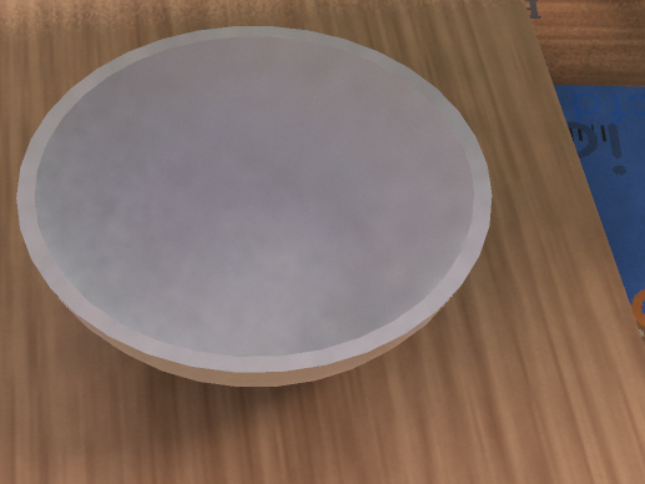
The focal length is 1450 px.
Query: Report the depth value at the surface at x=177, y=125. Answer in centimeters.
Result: About 27.3 centimetres.
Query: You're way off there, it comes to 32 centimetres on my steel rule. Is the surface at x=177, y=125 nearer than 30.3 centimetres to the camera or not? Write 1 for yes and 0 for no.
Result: 0
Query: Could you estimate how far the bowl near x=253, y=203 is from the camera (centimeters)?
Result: About 31.7 centimetres.
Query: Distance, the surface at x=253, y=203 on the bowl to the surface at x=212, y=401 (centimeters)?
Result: About 5 centimetres.
